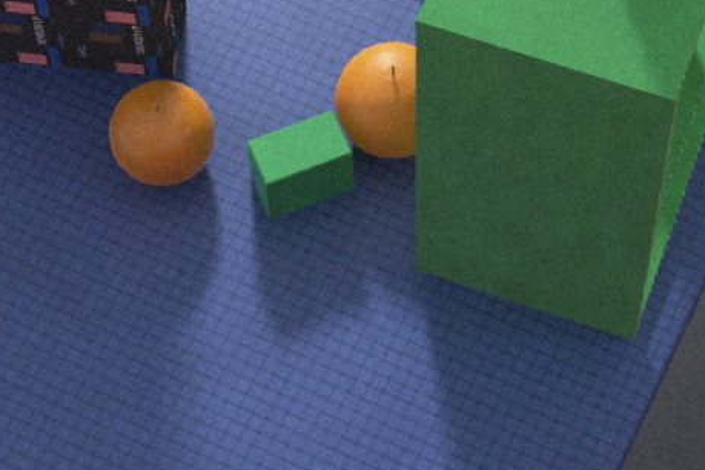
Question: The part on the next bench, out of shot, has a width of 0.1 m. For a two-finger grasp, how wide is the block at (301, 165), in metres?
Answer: 0.07

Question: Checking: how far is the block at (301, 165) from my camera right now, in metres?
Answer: 1.87

